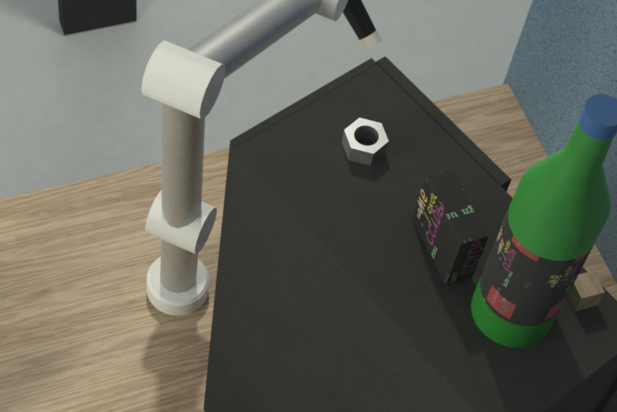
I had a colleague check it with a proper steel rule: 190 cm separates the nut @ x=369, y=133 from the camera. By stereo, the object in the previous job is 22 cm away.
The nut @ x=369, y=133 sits 190 cm from the camera.
